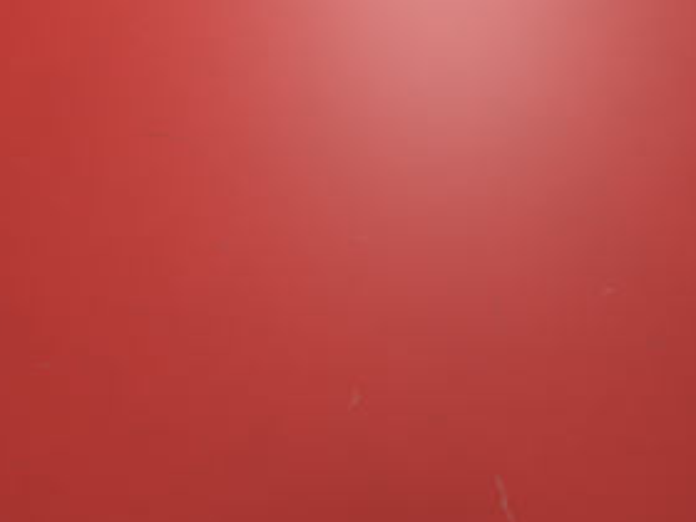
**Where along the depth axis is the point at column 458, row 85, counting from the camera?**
Roughly 33.6 centimeters.

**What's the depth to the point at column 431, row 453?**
28.9 centimeters.

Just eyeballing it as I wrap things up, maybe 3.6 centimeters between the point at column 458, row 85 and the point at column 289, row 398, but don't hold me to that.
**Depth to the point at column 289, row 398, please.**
29.8 centimeters, roughly.

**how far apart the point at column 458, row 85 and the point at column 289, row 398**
approx 14.1 centimeters

